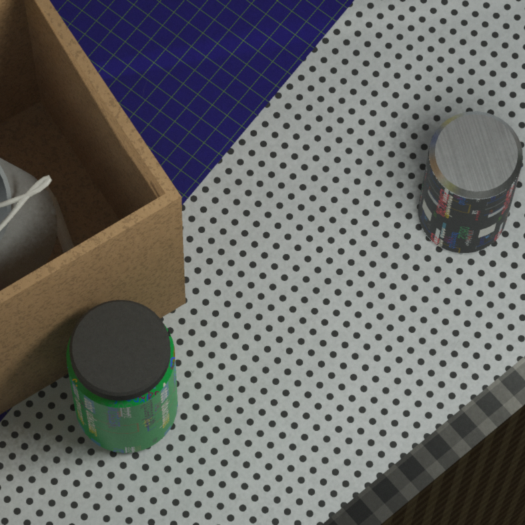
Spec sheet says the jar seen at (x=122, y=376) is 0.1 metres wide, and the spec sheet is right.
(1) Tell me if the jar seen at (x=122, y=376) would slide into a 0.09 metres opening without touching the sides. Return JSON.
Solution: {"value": false}
